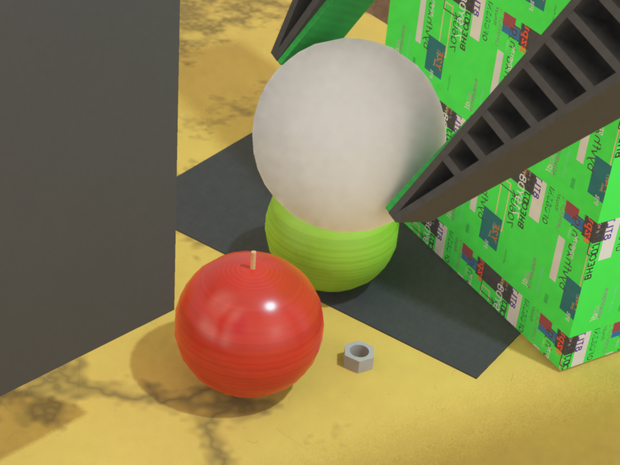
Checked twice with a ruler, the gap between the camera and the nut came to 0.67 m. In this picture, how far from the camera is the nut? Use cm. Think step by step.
Distance from the camera = 67.0 cm (your figure)
There's nothing to calculate: the depth is 67.0 cm.
